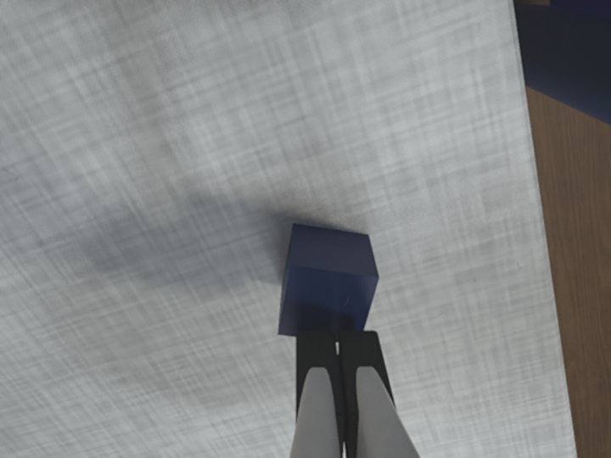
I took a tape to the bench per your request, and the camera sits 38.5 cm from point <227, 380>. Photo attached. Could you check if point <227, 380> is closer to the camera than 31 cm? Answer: no
